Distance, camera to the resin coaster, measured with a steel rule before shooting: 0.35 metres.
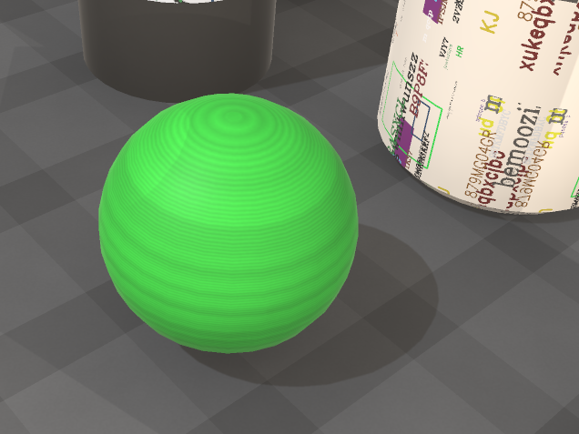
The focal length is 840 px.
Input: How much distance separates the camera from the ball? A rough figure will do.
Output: 0.19 metres
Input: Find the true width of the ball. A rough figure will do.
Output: 0.06 metres
